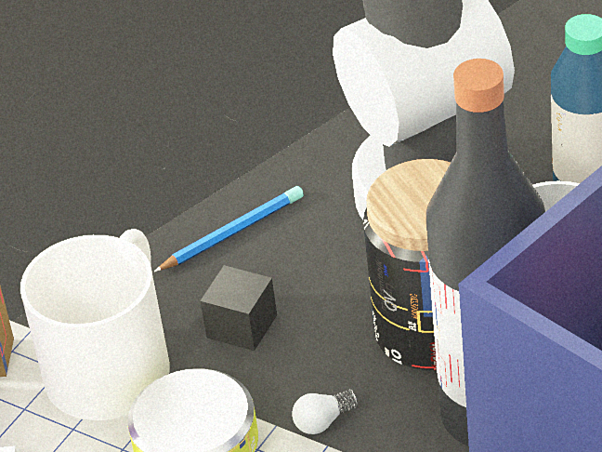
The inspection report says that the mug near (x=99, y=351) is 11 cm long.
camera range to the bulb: 138 cm
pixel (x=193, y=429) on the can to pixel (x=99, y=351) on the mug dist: 7 cm
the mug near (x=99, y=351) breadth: 7 cm
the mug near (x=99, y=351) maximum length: 11 cm
